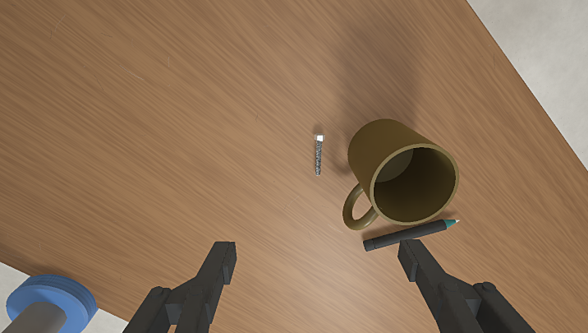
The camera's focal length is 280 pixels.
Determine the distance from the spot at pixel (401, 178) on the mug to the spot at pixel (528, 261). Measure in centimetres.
24.3cm.

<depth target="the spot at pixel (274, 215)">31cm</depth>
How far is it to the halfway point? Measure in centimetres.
15.5cm.

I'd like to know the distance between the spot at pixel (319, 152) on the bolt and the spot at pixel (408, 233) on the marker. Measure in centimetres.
14.2cm.

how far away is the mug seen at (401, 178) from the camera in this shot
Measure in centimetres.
28.5cm.

